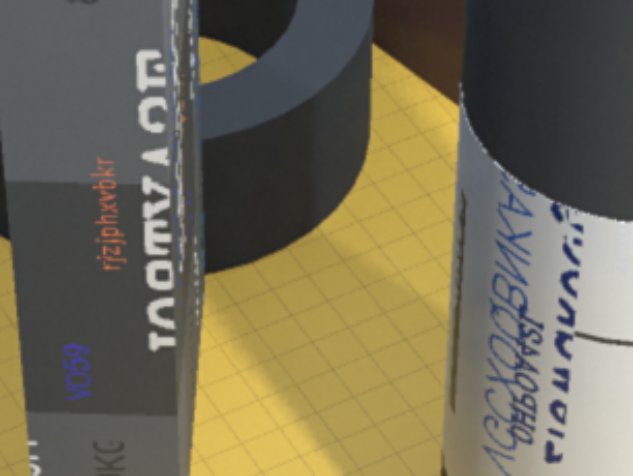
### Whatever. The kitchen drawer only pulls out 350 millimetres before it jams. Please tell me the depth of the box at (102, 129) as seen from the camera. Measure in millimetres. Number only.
648

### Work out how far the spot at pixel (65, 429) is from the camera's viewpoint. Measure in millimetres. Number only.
715

